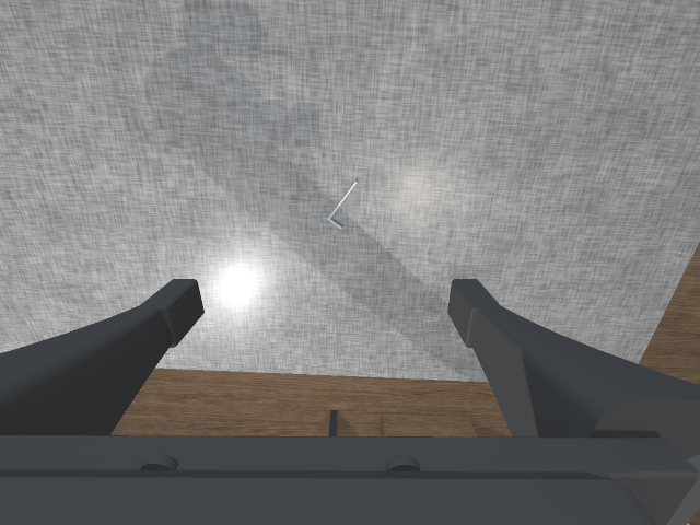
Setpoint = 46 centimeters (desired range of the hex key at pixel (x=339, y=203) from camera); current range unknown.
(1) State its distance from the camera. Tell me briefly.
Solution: Measured from the camera, the hex key at pixel (x=339, y=203) is 38.2 centimeters away.
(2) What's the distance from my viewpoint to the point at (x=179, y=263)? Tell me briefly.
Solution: The range from the camera to the point at (x=179, y=263) is 41.9 centimeters.
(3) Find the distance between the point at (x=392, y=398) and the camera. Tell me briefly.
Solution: The camera is separated from the point at (x=392, y=398) by 159.8 centimeters.
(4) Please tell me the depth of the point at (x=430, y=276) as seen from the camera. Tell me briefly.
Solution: Relative to the camera, the point at (x=430, y=276) sits at a depth of 42.3 centimeters.
